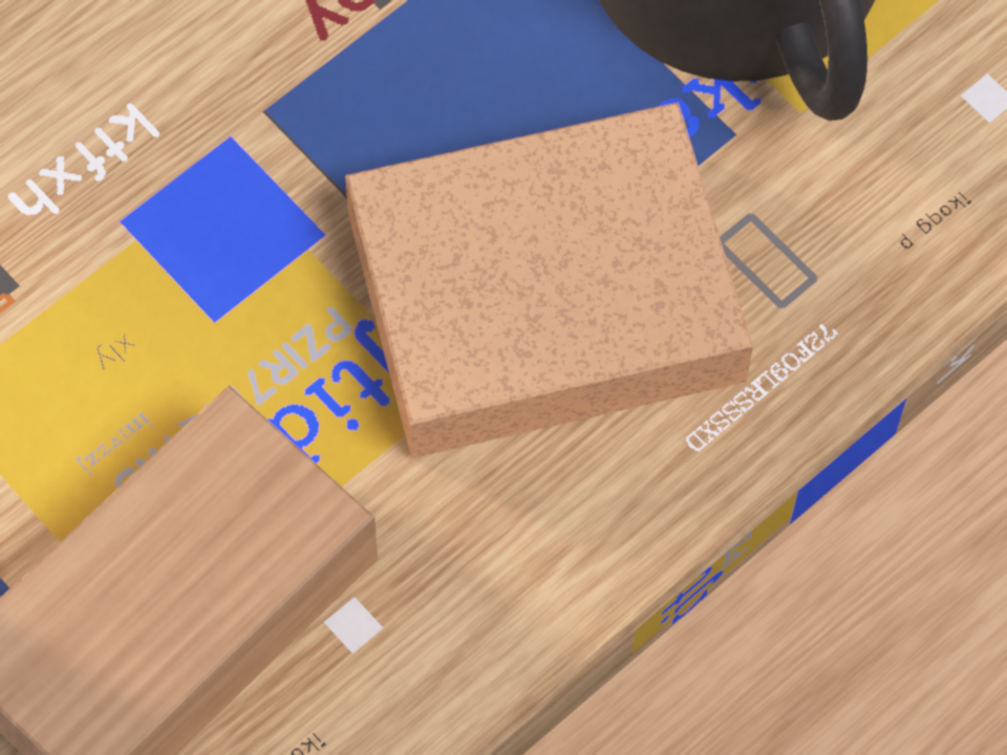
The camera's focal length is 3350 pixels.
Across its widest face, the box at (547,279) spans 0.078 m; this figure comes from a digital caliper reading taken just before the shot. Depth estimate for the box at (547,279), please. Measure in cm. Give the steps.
True span = 7.8 cm (your figure)
Endpoints: (376, 317), (720, 238)
Apparent span = √((720 − 376)² + (317 − 238)²) = 353 px
Depth = focal length × true span / apparent span = 3350 × 7.8 / 353 = 74.0 cm
